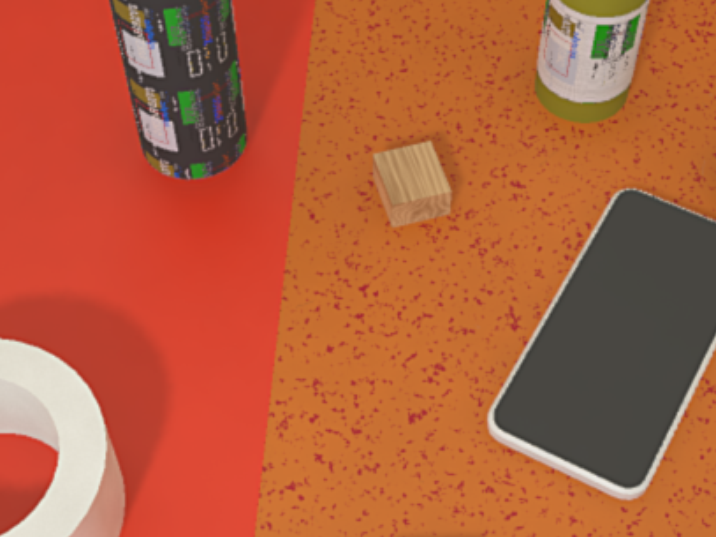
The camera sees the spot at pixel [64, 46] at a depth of 73 cm.
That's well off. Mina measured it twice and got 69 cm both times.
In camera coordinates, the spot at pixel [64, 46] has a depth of 69 cm.
